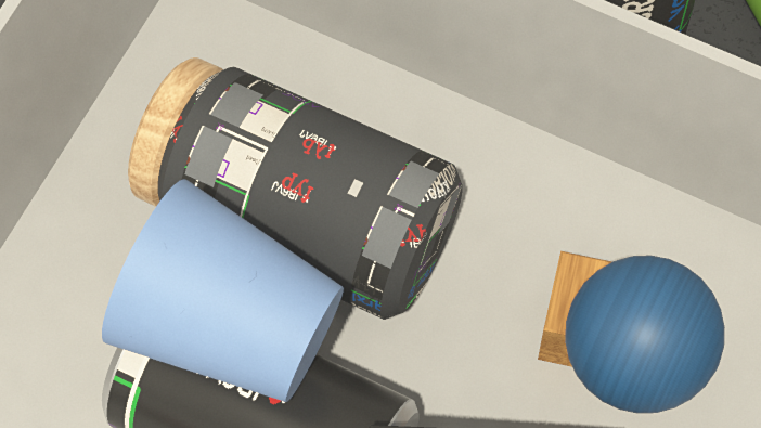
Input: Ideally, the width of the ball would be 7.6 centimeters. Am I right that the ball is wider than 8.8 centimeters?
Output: no
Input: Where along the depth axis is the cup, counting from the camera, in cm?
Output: 65.6
